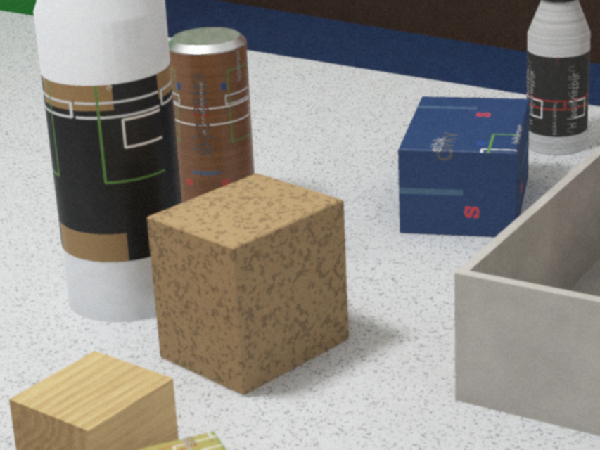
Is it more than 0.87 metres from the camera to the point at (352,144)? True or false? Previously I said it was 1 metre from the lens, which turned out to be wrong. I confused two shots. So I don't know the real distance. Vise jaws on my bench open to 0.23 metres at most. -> true
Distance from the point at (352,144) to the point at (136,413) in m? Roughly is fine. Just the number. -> 0.49
